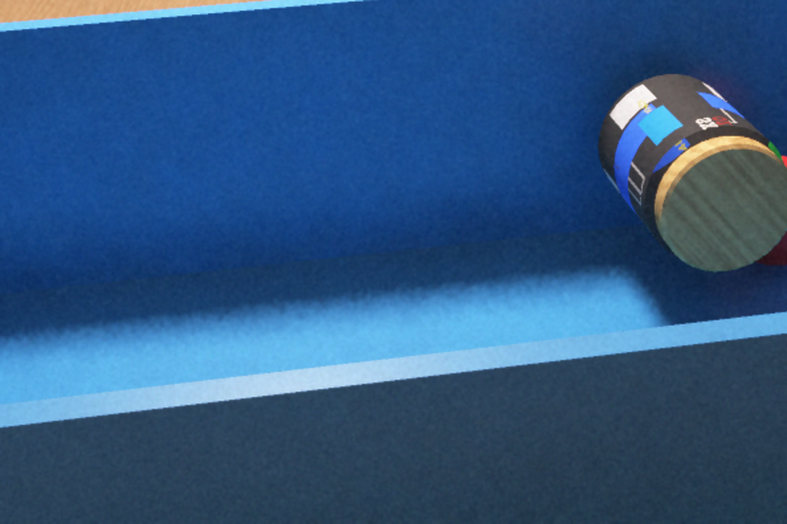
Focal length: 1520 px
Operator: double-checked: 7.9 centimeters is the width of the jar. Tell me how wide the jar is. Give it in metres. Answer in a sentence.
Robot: The physical width of the jar comes out to 0.079 m.
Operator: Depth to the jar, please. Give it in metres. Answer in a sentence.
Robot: The distance from the camera to the jar is 0.808 m.
